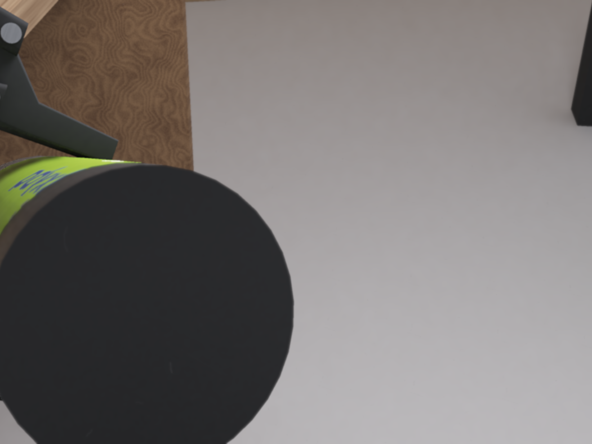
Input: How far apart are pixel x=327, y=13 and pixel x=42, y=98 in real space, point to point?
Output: 2030 mm
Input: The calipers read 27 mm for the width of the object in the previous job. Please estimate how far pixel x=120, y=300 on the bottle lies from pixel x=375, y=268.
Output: 1756 mm
